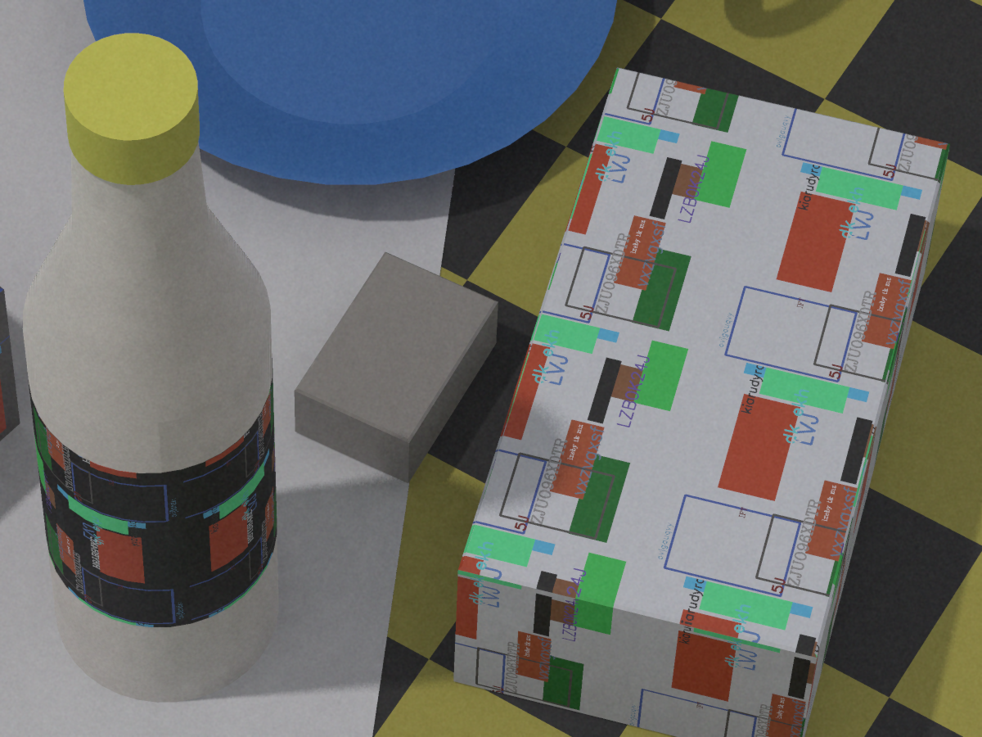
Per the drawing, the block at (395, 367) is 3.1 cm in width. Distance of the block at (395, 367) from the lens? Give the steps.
Real size = 3.1 cm, as given
Endpoints: (336, 328), (456, 404)
Apparent size = √((456 − 336)² + (404 − 328)²) = 142 px
Focal length ≈ 4340 px
Depth = focal length × real size / apparent size = 4340 × 3.1 / 142 = 94.7 cm
